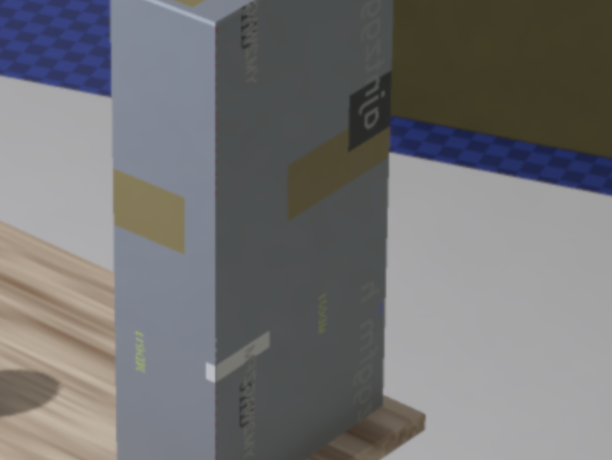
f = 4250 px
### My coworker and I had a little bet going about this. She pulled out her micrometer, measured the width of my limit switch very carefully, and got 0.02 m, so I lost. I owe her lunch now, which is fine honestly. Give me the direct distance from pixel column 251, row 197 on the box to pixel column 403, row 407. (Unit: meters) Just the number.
0.13

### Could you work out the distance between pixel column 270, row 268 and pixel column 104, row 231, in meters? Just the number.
0.56

